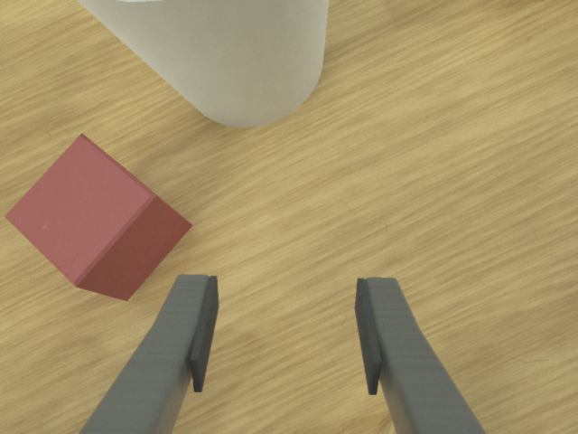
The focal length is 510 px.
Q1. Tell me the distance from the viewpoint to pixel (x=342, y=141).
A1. About 8 inches.

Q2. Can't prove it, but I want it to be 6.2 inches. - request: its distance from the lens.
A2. Pixel (x=342, y=141) sits about 8 inches away.

